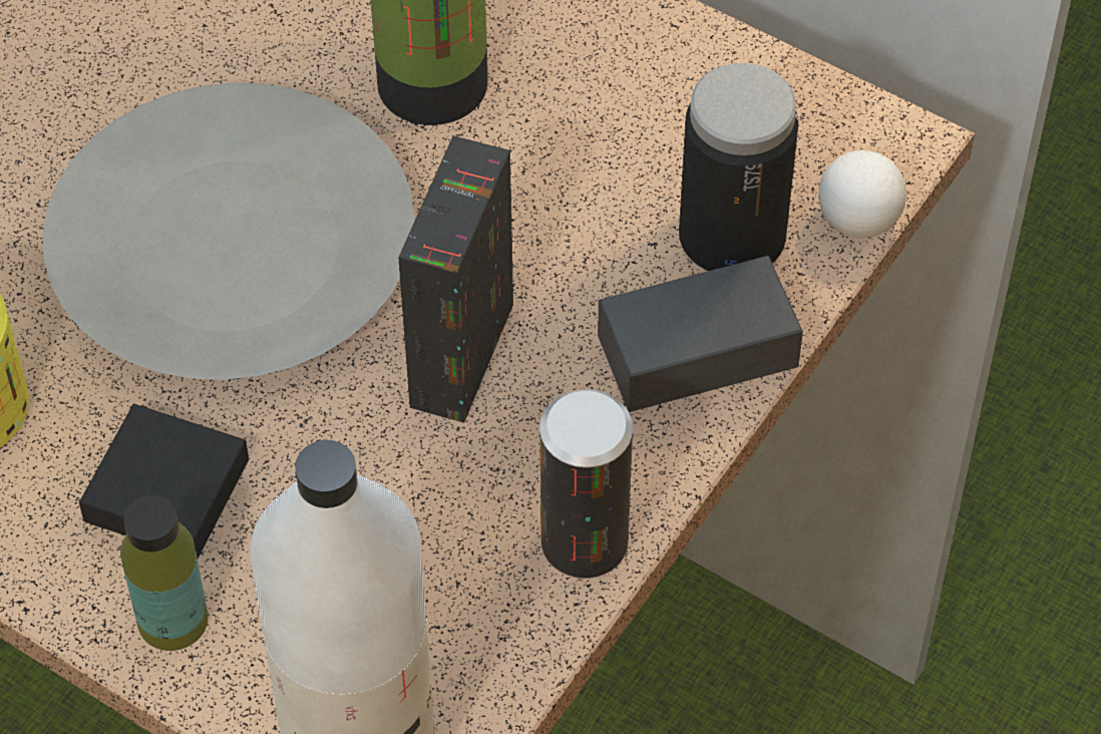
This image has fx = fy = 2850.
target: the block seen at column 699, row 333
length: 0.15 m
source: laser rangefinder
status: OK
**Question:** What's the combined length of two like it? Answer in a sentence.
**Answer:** That would be 0.3 m.

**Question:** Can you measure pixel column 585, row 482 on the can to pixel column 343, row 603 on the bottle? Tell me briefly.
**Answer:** 0.29 m

